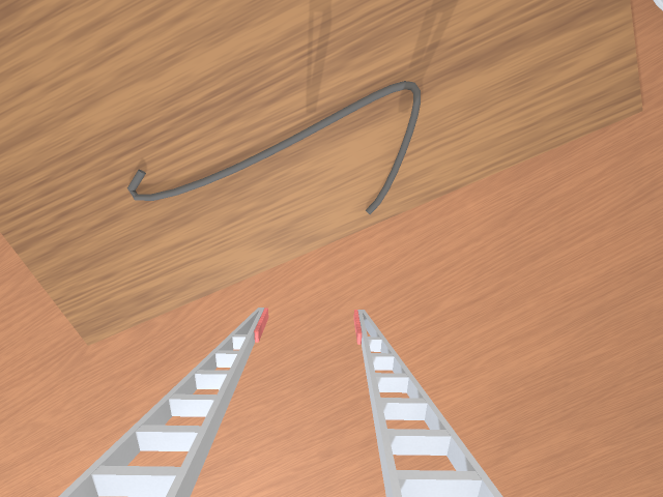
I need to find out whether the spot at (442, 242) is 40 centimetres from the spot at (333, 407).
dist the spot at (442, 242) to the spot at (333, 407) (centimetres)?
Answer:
Measured point to point, the spot at (442, 242) and the spot at (333, 407) are 19 centimetres apart.
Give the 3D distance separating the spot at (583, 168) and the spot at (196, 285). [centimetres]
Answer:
Going straight from the spot at (583, 168) to the spot at (196, 285) covers 32 centimetres.
